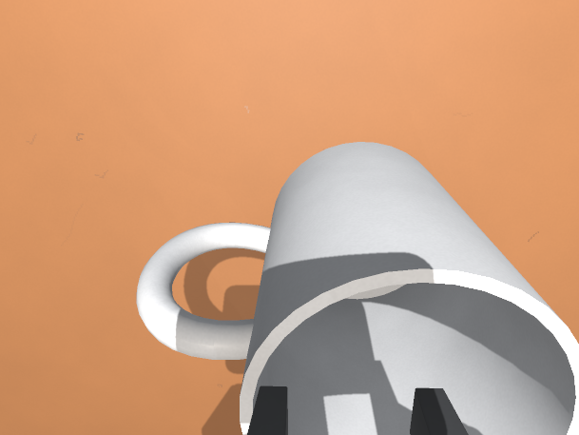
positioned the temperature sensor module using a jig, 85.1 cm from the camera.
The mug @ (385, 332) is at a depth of 17.8 cm.
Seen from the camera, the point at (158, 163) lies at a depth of 18.4 cm.
